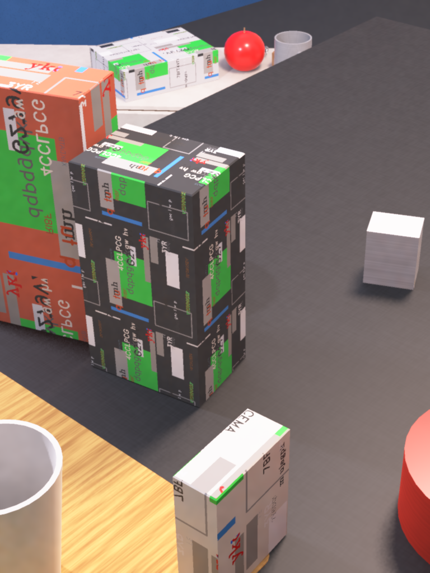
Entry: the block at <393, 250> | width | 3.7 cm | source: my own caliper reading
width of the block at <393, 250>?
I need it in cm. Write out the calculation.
Physical size ≈ 3.7 cm (your figure)
Answer: 3.7 cm
